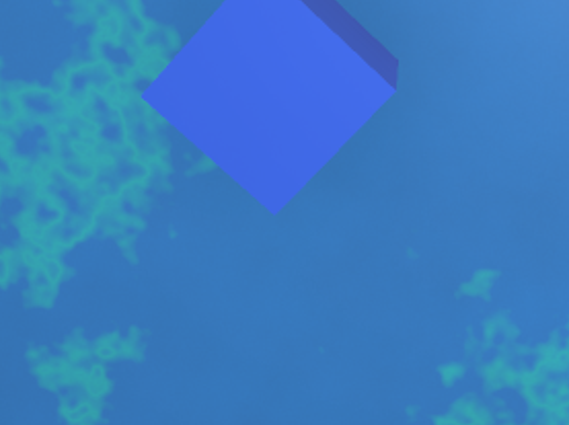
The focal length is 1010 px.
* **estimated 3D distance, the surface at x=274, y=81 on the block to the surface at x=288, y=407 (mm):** 112
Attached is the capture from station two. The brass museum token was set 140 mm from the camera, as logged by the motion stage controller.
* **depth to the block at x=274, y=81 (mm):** 225
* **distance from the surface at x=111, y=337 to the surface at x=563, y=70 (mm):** 148
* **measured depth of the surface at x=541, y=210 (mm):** 269
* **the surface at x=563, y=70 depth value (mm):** 256
